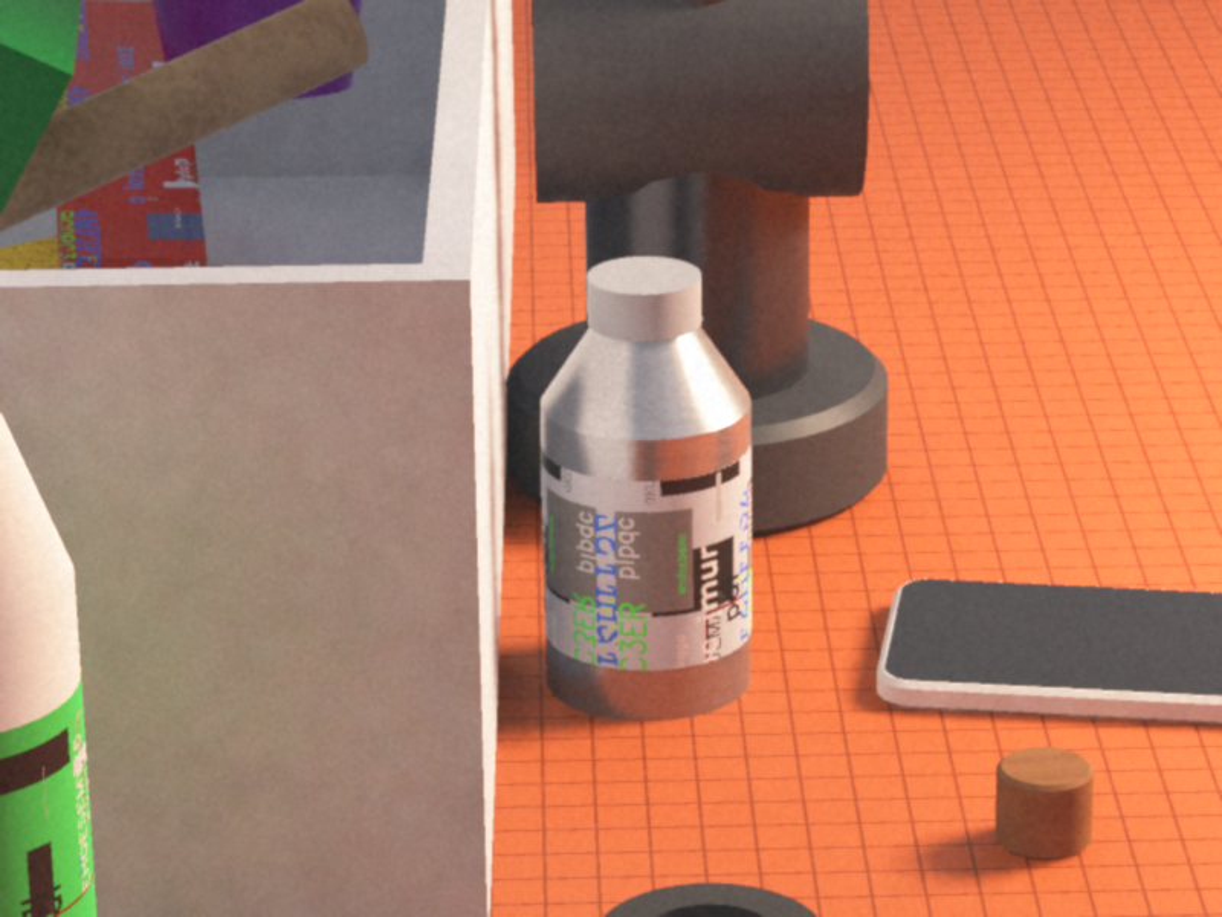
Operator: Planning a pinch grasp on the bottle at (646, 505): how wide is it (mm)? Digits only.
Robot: 55
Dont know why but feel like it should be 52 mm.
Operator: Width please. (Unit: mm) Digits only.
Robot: 55
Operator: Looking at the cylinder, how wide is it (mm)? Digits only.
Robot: 24
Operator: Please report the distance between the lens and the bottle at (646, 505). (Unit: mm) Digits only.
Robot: 1135
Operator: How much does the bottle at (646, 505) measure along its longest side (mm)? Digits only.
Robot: 123
